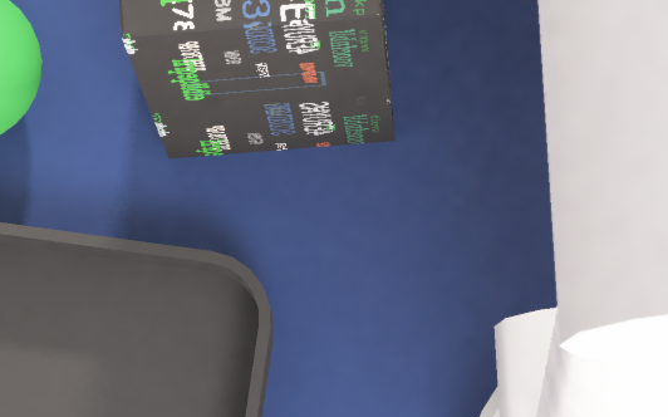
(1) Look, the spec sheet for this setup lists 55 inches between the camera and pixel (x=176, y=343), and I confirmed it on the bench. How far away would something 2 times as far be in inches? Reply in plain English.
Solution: That would be 110 inches.
